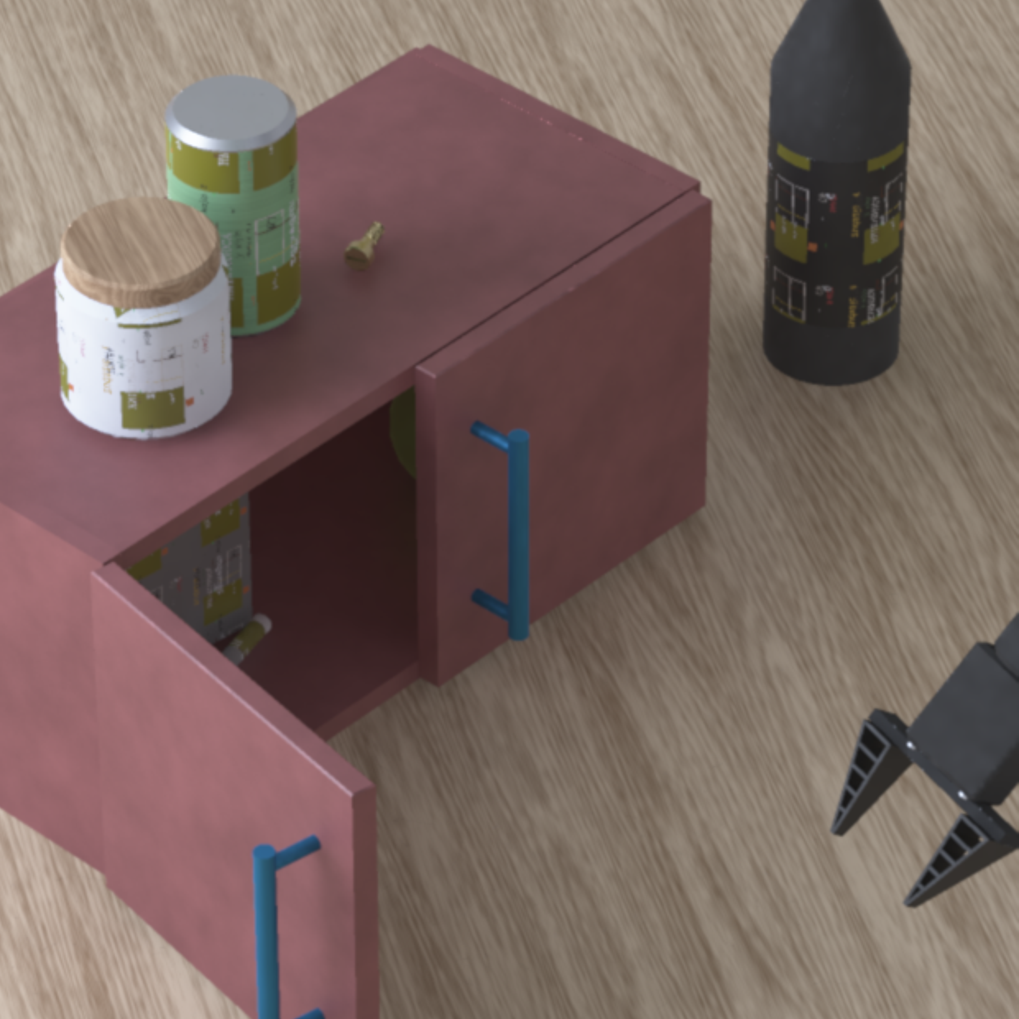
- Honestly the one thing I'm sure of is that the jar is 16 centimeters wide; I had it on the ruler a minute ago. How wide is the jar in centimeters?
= 16
